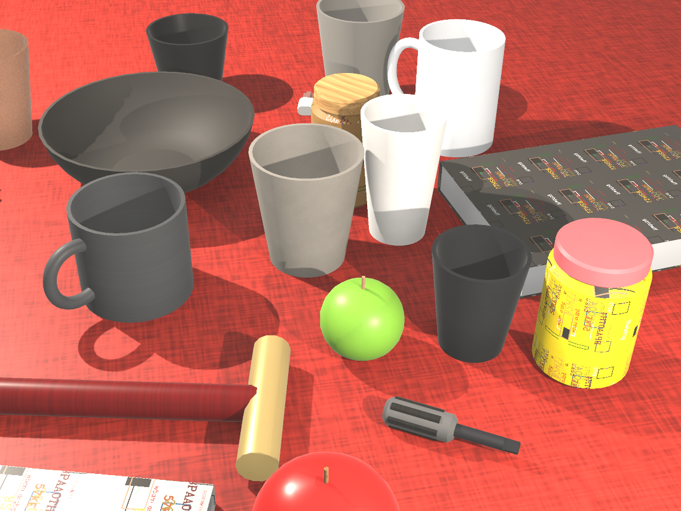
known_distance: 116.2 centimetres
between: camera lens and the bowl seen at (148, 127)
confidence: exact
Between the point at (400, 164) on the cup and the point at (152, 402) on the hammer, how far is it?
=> Roughly 34 centimetres.
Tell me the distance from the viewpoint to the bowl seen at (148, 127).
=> 116.2 centimetres.
